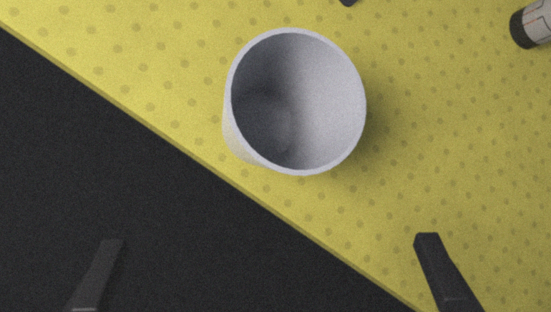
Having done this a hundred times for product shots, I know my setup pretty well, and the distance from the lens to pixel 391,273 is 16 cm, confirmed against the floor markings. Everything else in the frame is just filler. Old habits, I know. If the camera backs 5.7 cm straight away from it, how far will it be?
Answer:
21.7 cm
